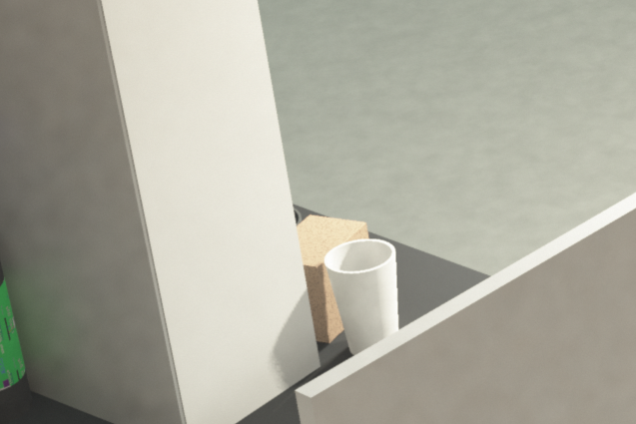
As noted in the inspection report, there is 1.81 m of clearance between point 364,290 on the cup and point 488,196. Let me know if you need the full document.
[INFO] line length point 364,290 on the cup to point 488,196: 1.81 m.
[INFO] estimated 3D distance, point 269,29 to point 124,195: 2.78 m.
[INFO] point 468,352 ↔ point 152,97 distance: 0.36 m.
